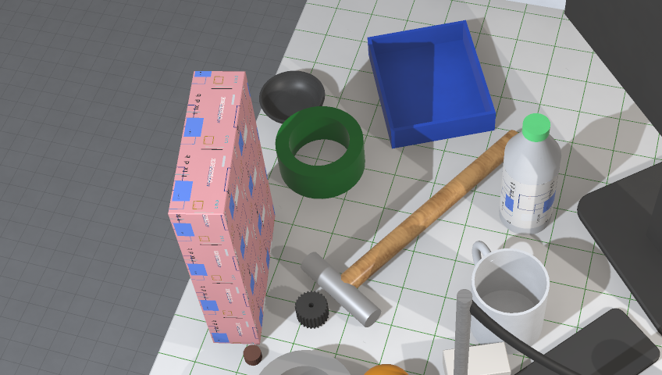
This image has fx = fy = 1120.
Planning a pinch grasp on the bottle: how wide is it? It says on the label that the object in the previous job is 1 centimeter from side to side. 6 centimeters
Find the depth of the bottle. 126 centimeters
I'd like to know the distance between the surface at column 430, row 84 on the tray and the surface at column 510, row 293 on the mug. 33 centimeters
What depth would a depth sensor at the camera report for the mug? 131 centimeters
